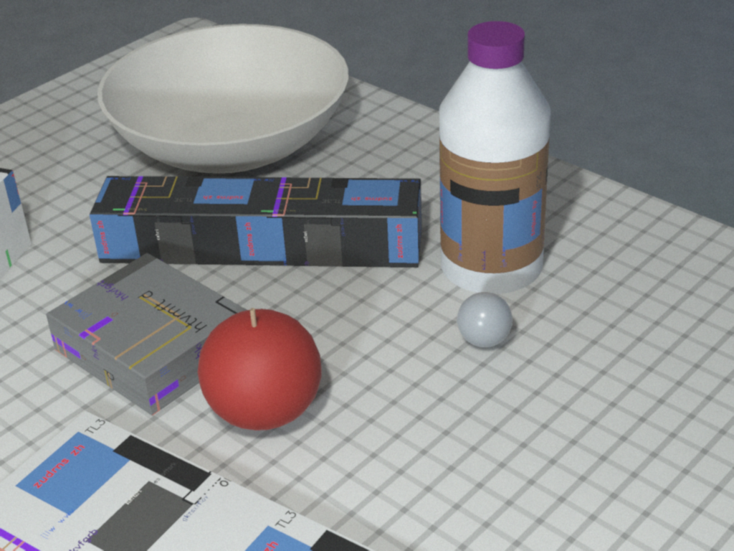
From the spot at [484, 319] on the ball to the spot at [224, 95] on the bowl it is 13.1 inches.
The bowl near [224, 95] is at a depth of 36.1 inches.
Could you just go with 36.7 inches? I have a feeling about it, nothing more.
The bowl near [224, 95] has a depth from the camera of 36.1 inches.
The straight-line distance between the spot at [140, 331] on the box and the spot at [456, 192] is 7.4 inches.
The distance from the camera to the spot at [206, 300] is 27.3 inches.
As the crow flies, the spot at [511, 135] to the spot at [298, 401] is 7.1 inches.
